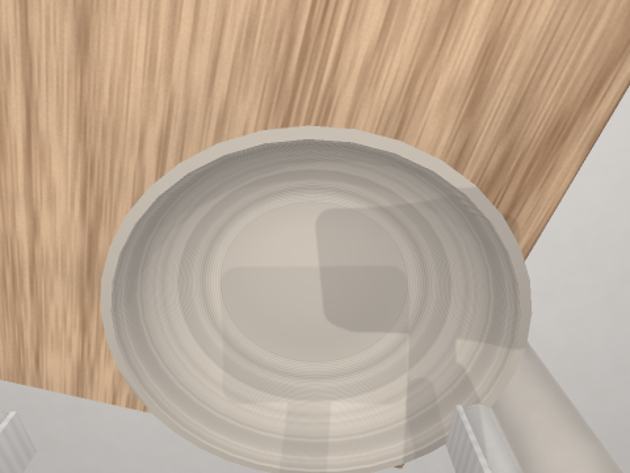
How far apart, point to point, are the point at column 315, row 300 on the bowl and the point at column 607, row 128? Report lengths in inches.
35 inches
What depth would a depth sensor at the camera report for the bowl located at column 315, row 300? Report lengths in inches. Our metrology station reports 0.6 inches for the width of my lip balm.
5.5 inches
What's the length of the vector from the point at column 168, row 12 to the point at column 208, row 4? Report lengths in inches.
0.4 inches
